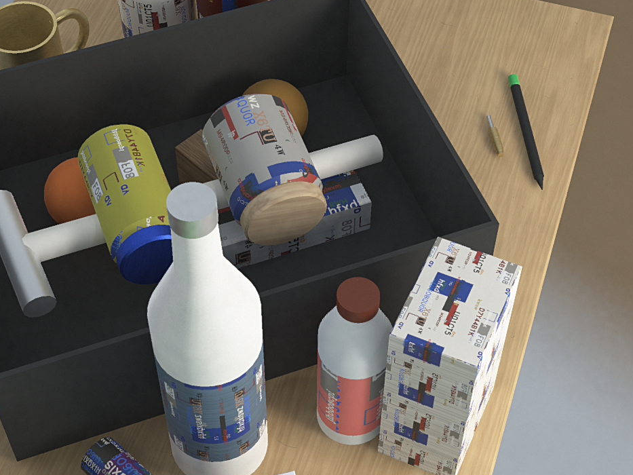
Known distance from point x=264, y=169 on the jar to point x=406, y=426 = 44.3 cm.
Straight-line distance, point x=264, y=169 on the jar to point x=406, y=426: 44.3 cm.
